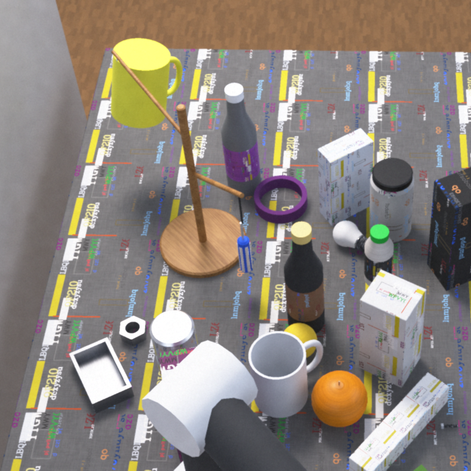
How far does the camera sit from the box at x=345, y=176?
1.81 m

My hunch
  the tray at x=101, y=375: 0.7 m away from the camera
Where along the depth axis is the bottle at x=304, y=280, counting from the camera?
1.63 m

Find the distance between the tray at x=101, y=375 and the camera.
1.69 m

